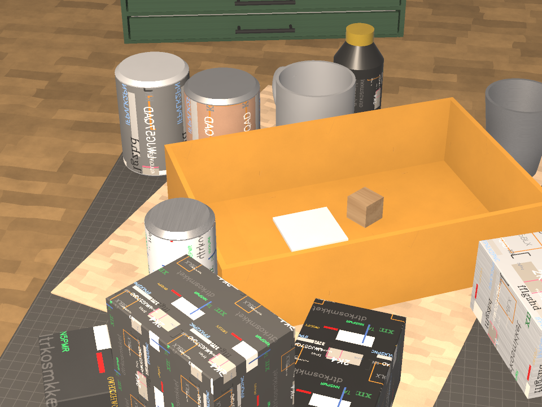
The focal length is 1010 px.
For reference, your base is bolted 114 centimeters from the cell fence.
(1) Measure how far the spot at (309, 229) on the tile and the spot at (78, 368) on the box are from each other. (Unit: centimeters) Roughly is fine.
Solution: About 29 centimeters.
